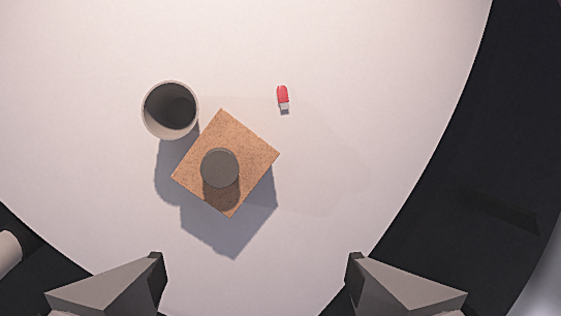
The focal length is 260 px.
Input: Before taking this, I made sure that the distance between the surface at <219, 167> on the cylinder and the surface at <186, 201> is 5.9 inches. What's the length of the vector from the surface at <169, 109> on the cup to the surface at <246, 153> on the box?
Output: In the real scene, the surface at <169, 109> on the cup and the surface at <246, 153> on the box are separated by 5.9 inches, point to point.
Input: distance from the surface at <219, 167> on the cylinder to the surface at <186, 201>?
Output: The straight-line distance between the surface at <219, 167> on the cylinder and the surface at <186, 201> is 5.9 inches.
